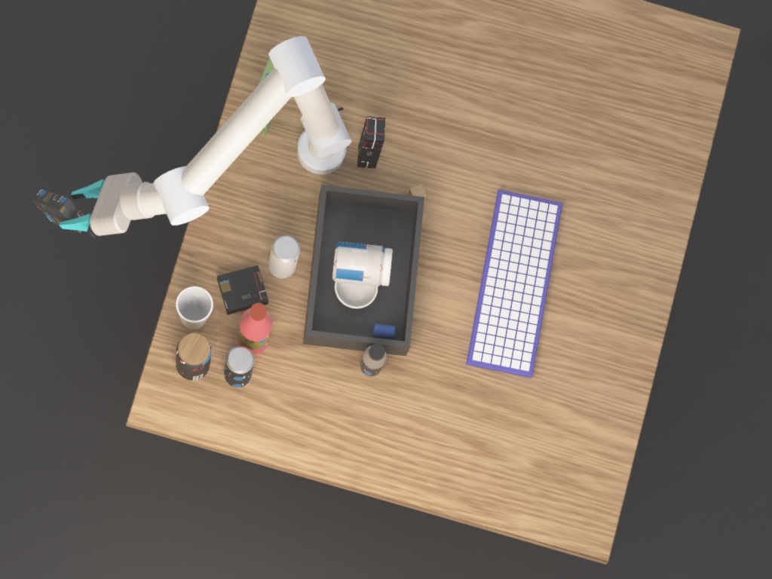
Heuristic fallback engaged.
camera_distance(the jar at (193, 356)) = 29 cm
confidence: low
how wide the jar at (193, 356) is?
6 cm.
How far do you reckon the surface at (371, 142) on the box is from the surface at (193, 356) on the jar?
53 cm.
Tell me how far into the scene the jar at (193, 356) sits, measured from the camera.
440 cm.
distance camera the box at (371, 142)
451 cm.
